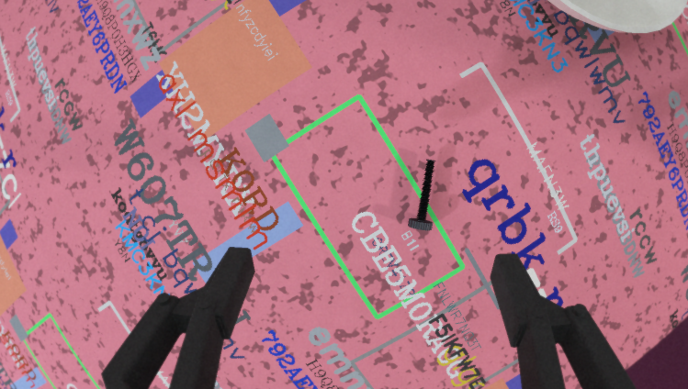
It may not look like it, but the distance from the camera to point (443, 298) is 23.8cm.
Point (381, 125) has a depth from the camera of 23cm.
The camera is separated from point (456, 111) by 22.6cm.
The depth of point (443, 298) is 23.8cm.
